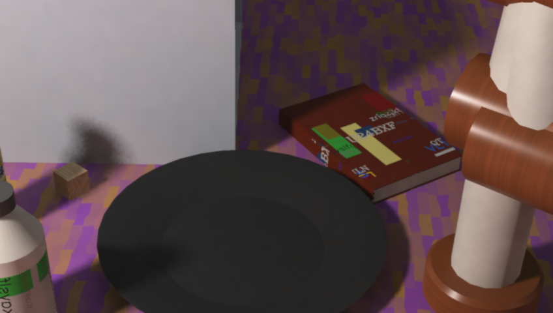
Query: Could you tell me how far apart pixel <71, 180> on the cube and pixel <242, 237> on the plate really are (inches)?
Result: 7.1 inches
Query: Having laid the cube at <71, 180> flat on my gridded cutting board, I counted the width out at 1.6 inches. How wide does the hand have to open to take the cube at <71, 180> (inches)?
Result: 1.6 inches
